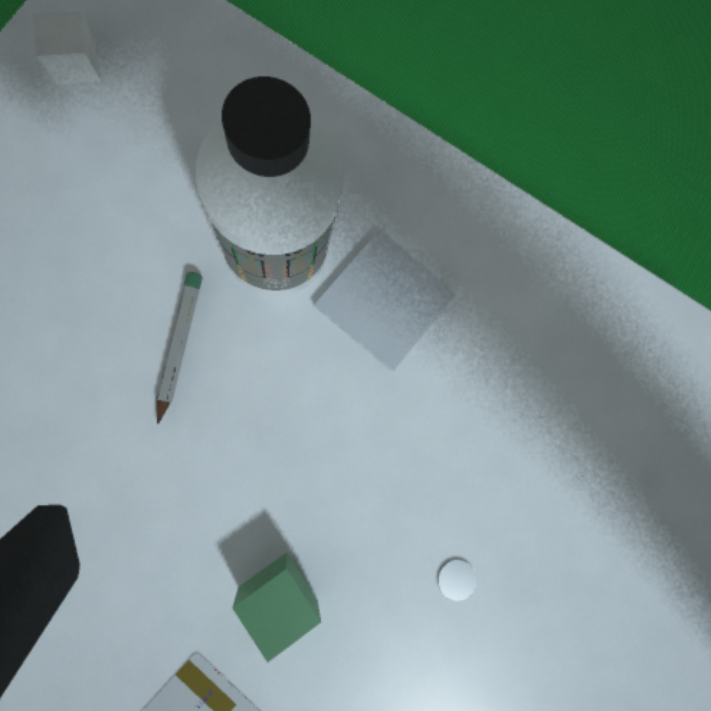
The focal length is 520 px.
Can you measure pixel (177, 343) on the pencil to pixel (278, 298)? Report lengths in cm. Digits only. 6.3
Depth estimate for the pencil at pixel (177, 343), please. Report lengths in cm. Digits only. 28.9
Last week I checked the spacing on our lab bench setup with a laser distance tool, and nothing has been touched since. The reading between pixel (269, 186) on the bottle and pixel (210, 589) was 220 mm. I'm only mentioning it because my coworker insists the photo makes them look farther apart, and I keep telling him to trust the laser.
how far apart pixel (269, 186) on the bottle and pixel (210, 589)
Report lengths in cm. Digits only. 22
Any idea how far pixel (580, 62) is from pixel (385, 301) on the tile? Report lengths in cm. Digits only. 139.8
